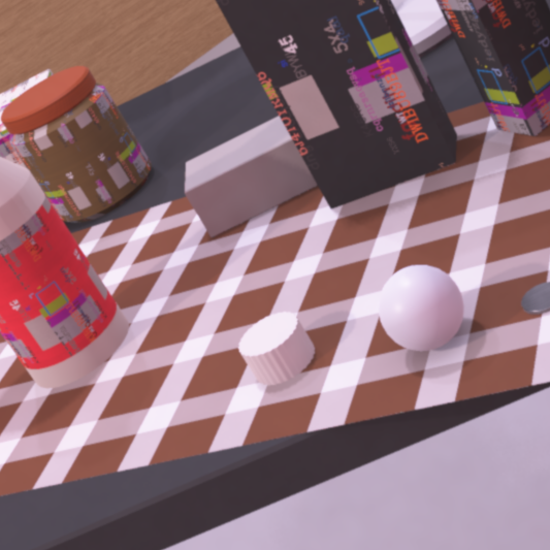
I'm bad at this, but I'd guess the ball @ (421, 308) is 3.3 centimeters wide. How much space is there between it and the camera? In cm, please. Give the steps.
Actual size: about 3.9 cm
Edge pixels: (379, 308), (463, 308)
Apparent size = 463 - 379 = 84 px
Focal length: about 1200 px
Distance = focal length * actual size / apparent size = 1200 * 3.9 / 84 = 55.7 cm
